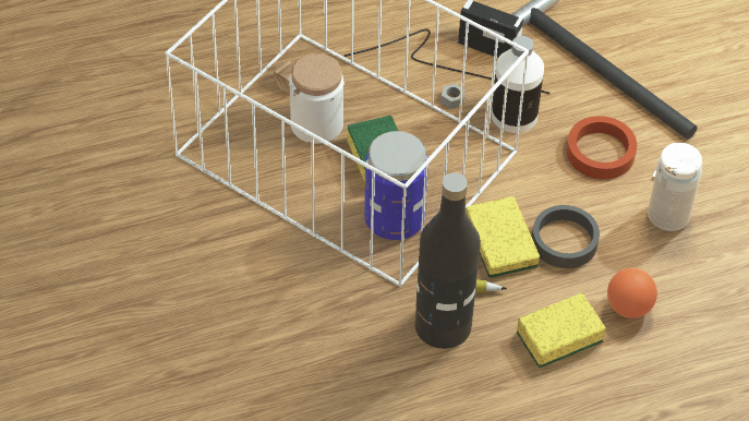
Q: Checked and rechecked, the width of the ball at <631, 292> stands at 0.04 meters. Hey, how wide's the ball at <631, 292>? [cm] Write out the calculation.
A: Physical span ≈ 4.0 cm (your figure)
No estimate is needed, so the answer is 4.0 cm.
